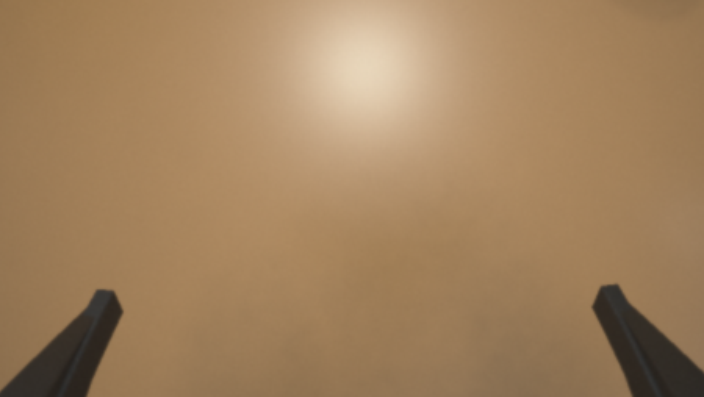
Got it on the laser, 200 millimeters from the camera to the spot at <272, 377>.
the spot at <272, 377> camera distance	200 millimeters
